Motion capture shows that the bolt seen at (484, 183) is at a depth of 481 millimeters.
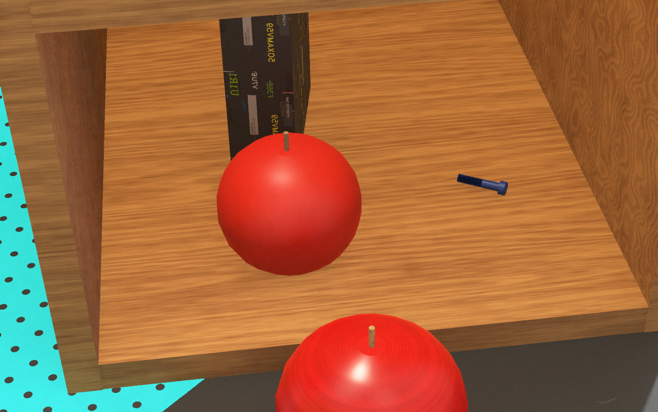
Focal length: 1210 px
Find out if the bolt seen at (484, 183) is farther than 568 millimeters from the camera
no

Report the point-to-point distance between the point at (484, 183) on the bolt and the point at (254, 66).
Straight line: 103 millimeters.

